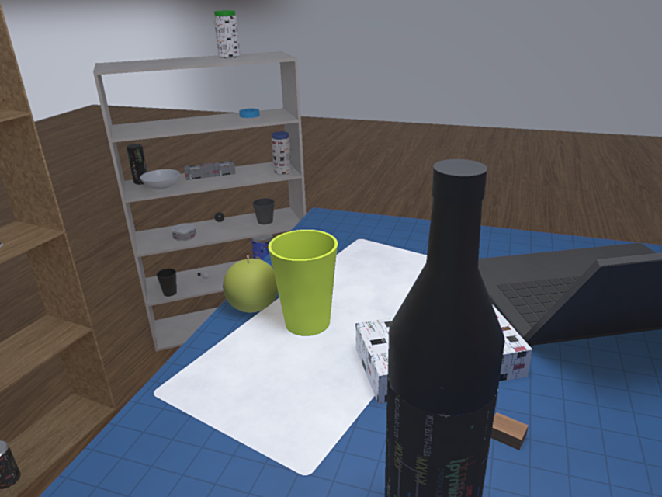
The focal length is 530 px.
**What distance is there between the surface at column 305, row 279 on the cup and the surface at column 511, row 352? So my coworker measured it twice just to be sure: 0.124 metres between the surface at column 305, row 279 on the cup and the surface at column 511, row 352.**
0.124 metres.

